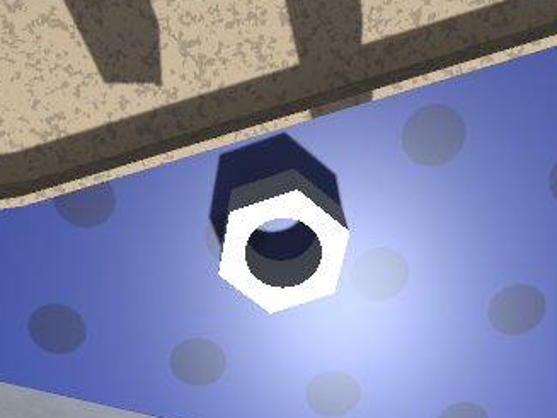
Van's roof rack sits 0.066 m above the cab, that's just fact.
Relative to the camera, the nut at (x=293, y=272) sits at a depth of 0.216 m.
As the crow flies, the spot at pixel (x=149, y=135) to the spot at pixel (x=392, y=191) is 0.07 m.
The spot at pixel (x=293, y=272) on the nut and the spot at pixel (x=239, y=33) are 0.067 m apart.
